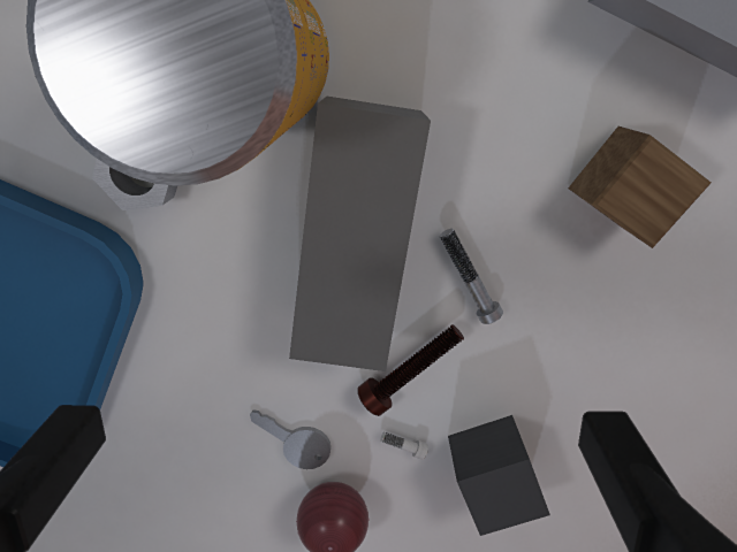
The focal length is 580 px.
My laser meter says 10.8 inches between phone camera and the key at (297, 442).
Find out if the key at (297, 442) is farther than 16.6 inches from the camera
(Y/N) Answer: N
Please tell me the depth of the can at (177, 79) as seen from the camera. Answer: The camera is separated from the can at (177, 79) by 4.7 inches.
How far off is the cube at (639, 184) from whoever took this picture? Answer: The distance from the camera to the cube at (639, 184) is 8 inches.
